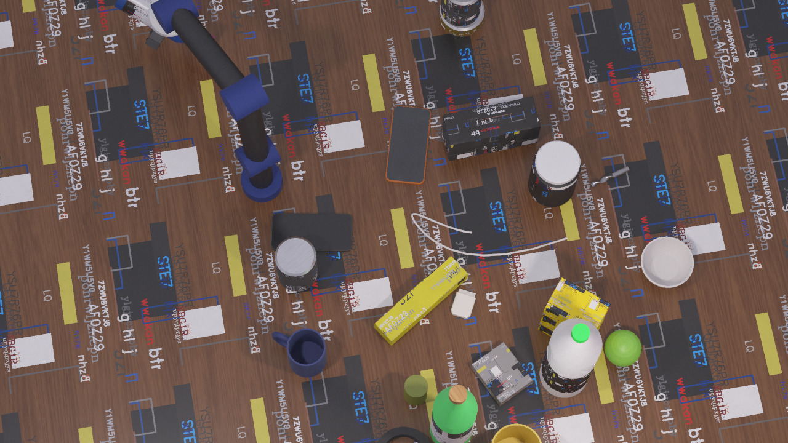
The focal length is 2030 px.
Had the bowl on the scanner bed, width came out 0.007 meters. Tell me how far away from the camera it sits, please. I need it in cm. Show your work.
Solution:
0.007 meters can't be right, so I'll go by the picture.
Real span ≈ 9.5 cm
Edges: (641, 262), (693, 262)
Apparent span = 693 - 641 = 52 px
Distance from the camera = focal length · real span / apparent span = 2030 · 9.5 / 52 = 370.9 cm
